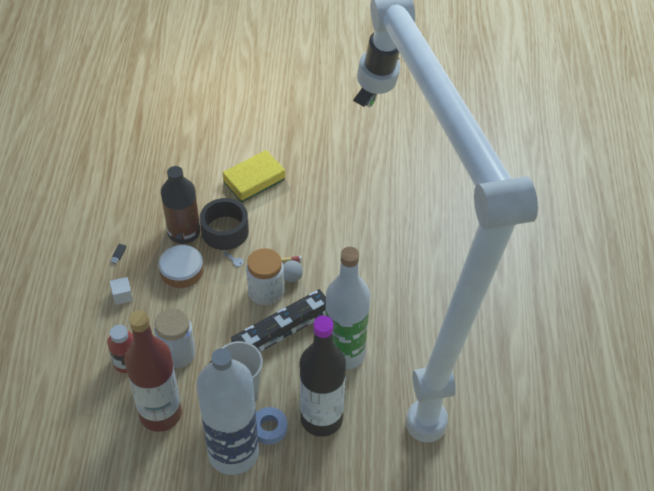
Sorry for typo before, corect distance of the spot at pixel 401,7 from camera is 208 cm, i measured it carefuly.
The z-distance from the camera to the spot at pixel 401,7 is 208 cm.
